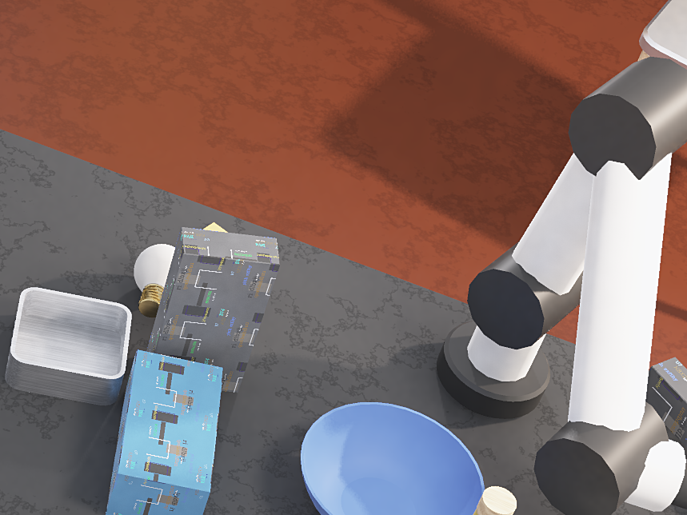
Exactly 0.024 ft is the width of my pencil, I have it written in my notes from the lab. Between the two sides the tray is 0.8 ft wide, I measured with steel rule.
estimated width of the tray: 0.8 ft
